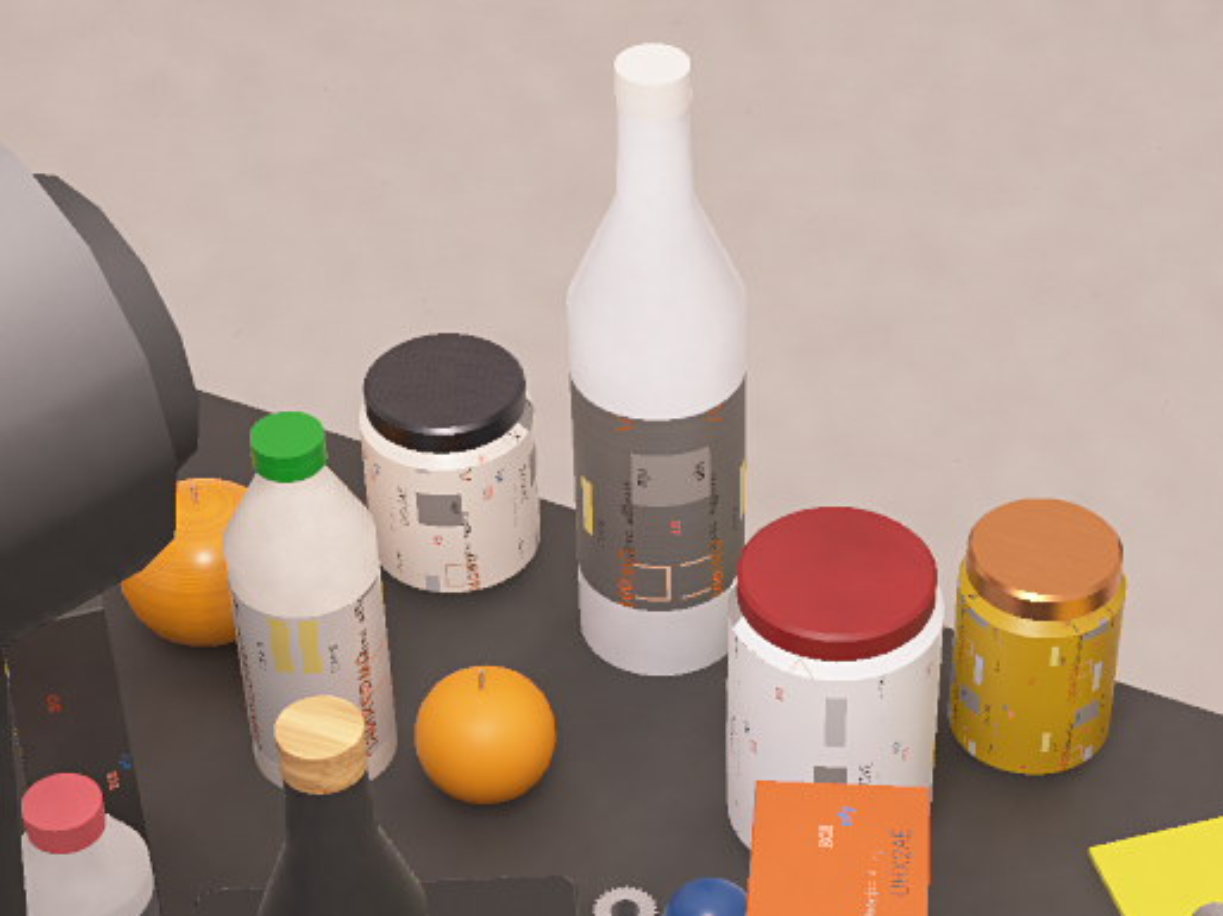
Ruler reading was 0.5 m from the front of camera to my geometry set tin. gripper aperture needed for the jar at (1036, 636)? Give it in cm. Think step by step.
Depth ≈ 127.0 cm
Edge pixels: (956, 629), (1120, 641)
Apparent span = √((1120 − 956)² + (641 − 629)²) = 164 px
Focal length ≈ 2980 px
True span = depth × apparent span / focal length = 127.0 × 164 / 2980 = 7.0 cm
